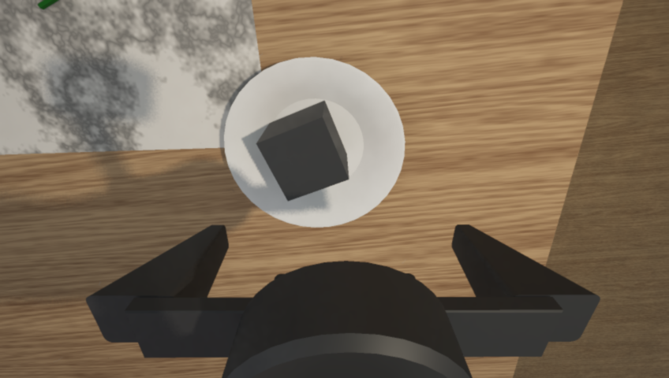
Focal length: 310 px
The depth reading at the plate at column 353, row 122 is 27.3 cm.
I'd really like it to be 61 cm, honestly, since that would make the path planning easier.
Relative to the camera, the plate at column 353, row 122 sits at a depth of 27.3 cm.
